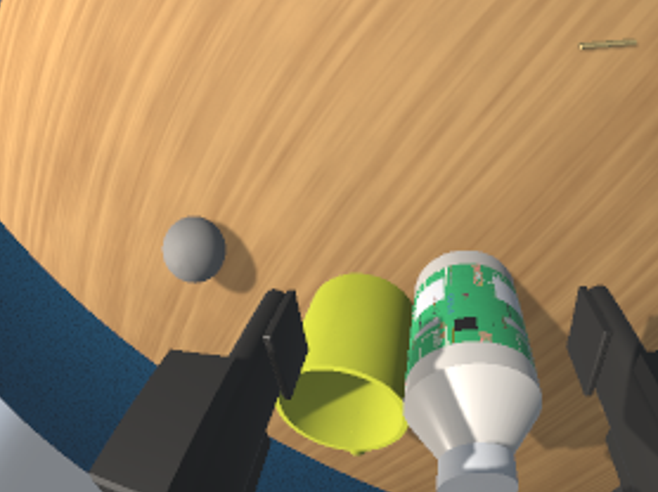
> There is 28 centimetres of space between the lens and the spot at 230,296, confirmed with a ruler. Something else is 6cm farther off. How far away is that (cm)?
34cm
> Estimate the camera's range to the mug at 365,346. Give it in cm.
19cm
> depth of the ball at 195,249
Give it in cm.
22.4cm
